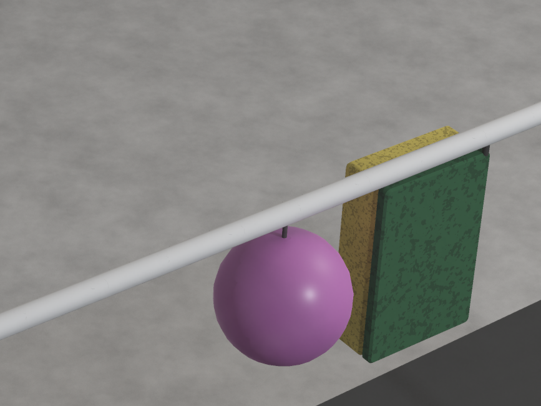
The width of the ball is 5.6 cm.
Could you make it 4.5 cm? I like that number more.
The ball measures 5.6 cm across.
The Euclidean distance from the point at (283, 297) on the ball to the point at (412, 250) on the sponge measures 9.2 cm.
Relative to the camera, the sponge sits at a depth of 91.3 cm.
